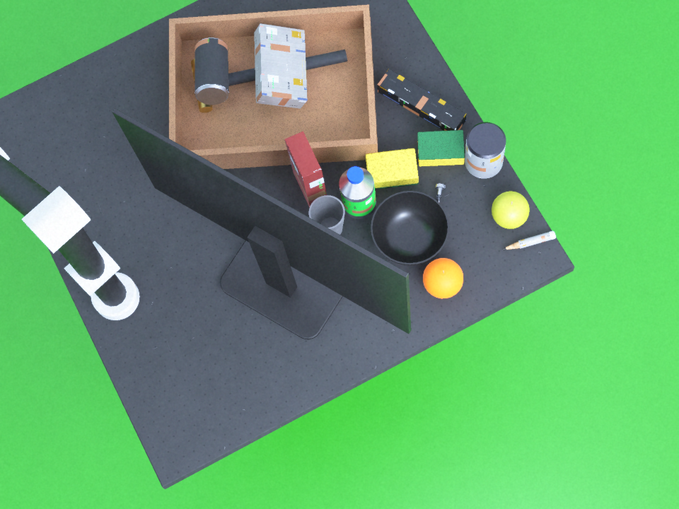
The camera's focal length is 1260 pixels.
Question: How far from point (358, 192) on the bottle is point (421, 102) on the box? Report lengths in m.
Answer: about 0.26 m

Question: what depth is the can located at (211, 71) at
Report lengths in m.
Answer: about 2.46 m

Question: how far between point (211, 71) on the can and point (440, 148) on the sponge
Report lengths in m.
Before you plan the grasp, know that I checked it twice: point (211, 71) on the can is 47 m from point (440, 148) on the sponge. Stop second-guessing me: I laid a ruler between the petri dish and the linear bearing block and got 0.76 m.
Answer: 47 m can't be right. It looks like about 0.47 m.

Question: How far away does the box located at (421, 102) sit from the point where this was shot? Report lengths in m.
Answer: about 2.47 m

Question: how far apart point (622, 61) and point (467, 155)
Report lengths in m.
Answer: about 1.11 m

